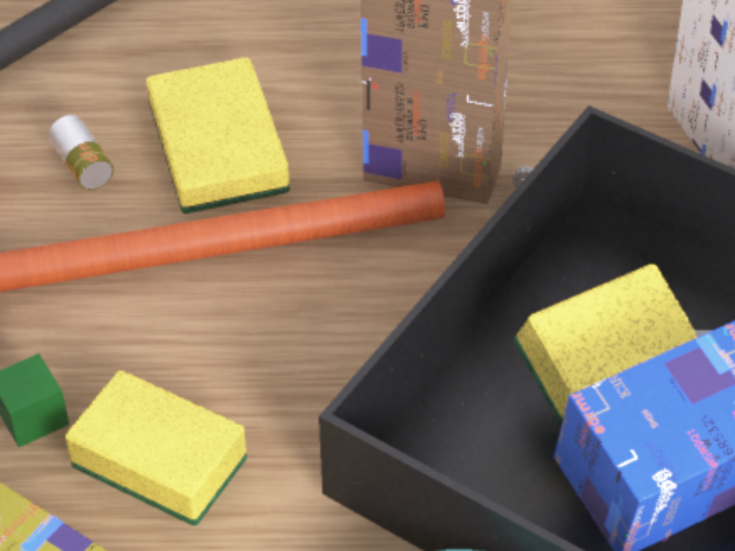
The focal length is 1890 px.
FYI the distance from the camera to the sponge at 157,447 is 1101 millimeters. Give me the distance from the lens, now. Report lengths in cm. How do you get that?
Distance from the camera = 110.1 cm (given)
No estimate is needed, so the answer is 110.1 cm.
